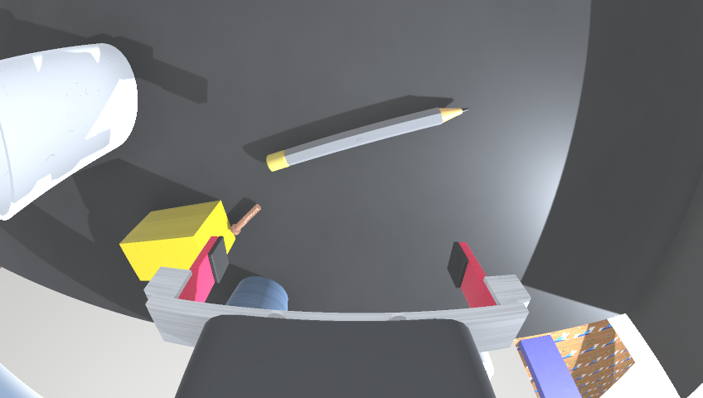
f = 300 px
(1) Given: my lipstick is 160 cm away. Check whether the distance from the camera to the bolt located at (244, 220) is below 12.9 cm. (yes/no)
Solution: No
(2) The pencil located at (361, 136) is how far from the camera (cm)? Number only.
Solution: 17.2
